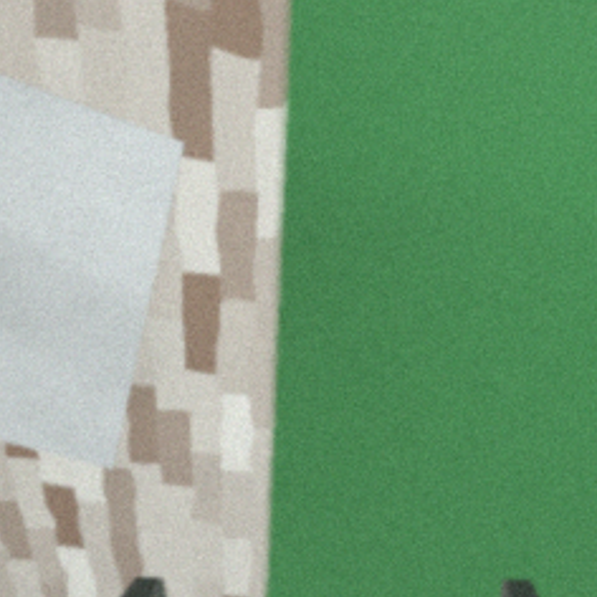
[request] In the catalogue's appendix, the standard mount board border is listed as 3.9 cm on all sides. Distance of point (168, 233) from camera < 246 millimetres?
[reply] No
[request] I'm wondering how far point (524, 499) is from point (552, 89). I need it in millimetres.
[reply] 816 millimetres
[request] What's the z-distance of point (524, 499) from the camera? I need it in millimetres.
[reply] 1282 millimetres
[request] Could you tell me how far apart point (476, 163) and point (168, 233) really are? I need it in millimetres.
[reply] 682 millimetres
